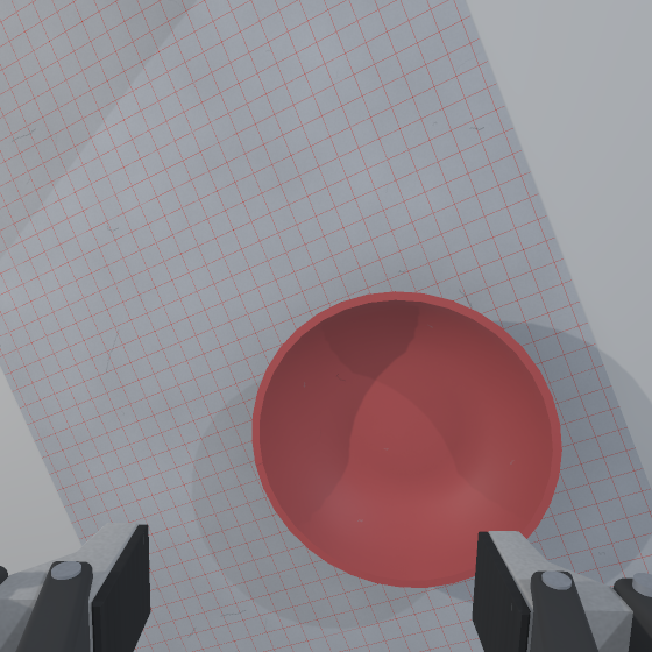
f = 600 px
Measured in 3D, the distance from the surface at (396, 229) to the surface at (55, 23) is 17 cm.
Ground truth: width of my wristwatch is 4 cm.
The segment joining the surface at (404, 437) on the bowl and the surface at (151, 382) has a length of 11 cm.
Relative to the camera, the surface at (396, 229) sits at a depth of 23 cm.
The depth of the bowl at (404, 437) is 24 cm.
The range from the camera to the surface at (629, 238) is 22 cm.
